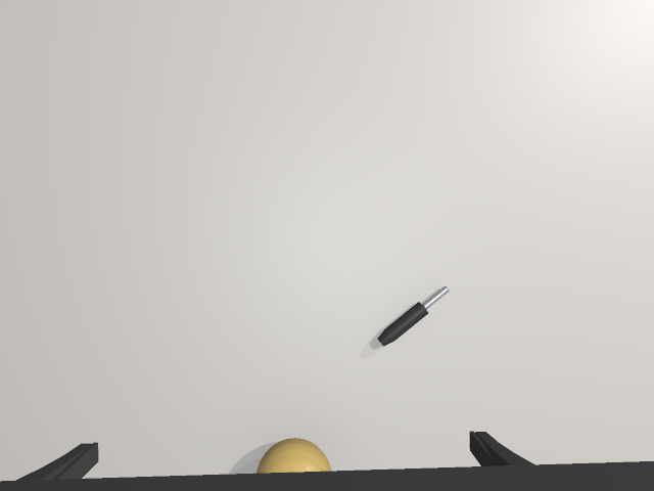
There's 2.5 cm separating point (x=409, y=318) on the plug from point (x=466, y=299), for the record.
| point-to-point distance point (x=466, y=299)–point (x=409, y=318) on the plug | 2.5 cm |
